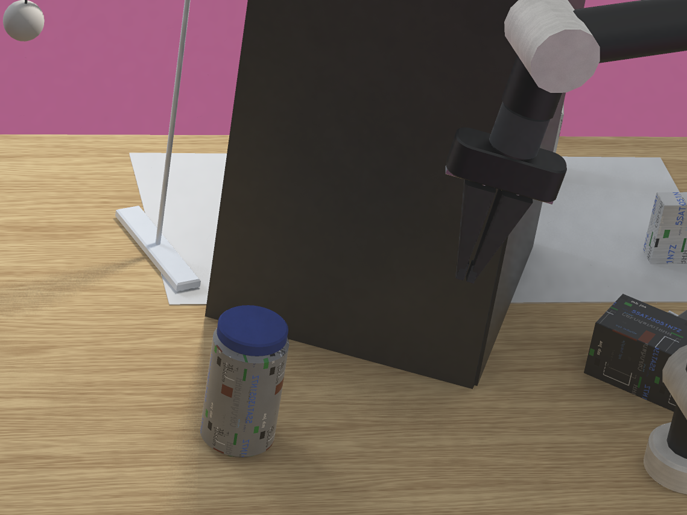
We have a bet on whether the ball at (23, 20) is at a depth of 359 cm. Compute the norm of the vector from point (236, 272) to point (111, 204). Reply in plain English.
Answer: Roughly 27 cm.
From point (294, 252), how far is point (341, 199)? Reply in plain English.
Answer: Roughly 9 cm.
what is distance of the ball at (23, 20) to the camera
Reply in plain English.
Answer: About 281 cm.
